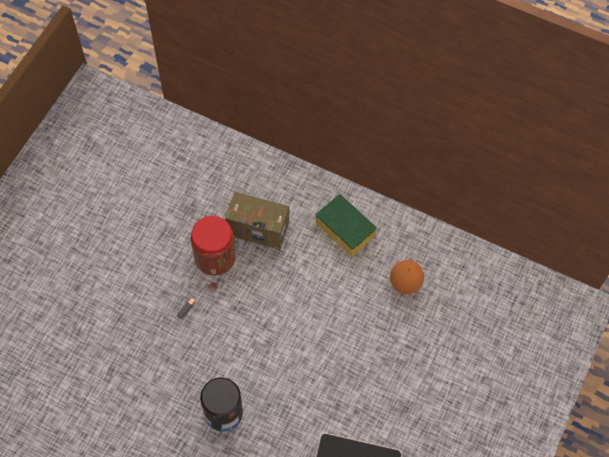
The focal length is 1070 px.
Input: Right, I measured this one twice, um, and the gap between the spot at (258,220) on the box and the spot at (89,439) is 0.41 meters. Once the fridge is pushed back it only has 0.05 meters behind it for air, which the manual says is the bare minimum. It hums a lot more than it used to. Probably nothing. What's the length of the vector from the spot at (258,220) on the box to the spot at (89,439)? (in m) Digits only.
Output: 0.41
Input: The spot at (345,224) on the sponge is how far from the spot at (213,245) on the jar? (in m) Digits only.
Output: 0.22
